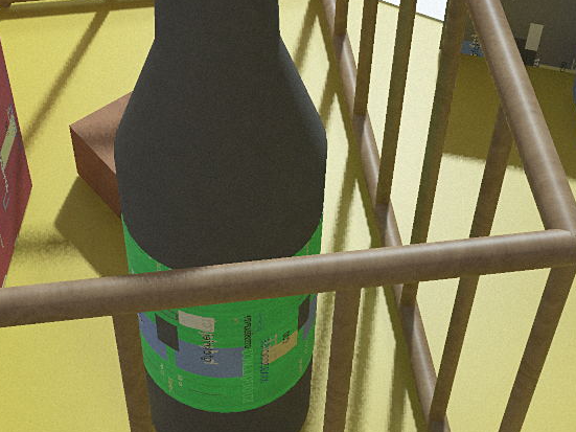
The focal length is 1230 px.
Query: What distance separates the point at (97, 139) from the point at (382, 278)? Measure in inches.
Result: 9.6 in
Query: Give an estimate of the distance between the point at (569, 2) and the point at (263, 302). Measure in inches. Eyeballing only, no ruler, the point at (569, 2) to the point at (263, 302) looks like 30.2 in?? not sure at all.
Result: 9.6 in
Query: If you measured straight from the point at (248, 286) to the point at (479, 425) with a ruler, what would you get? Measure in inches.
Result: 8.2 in
